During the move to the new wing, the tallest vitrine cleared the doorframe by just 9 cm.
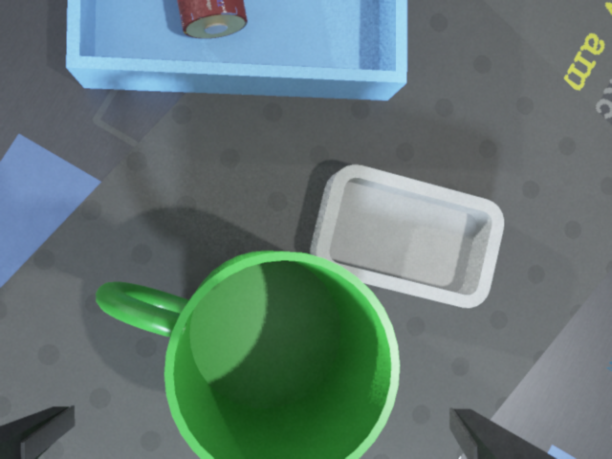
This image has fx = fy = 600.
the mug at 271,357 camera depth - 32 cm
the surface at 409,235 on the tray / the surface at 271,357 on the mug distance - 10 cm
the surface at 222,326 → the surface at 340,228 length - 8 cm
